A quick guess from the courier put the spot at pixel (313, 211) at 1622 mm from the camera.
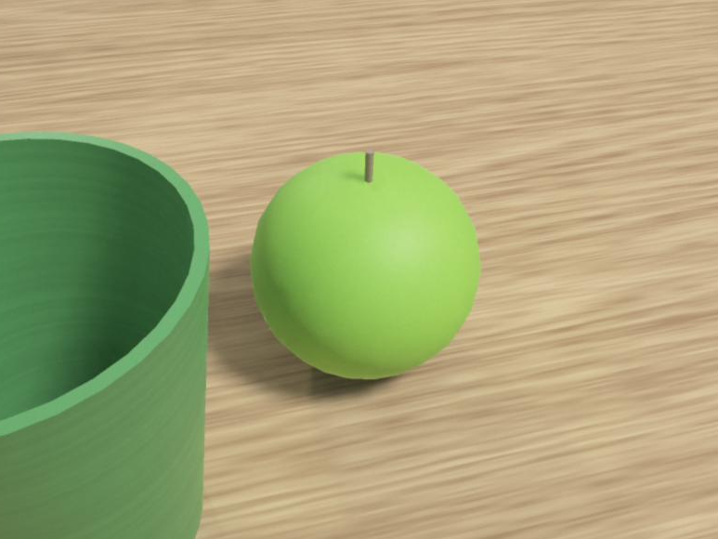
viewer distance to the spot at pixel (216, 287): 281 mm
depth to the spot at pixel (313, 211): 214 mm
